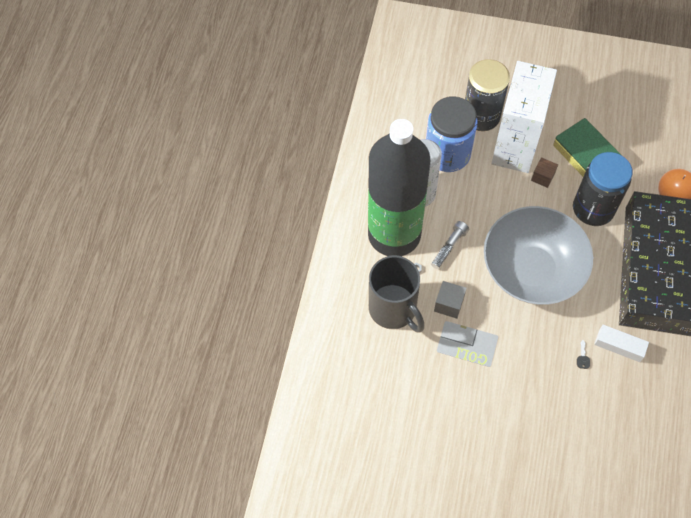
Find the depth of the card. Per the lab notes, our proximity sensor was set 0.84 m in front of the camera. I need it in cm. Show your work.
Real size ~ 5.2 cm
Edges: (463, 359), (472, 328)
Size in the image = sqrt((472 - 463)**2 + (359 - 328)**2) = 32 px
Focal length ~ 960 px
Distance = focal length * real size / size in the image = 960 * 5.2 / 32 = 156.0 cm
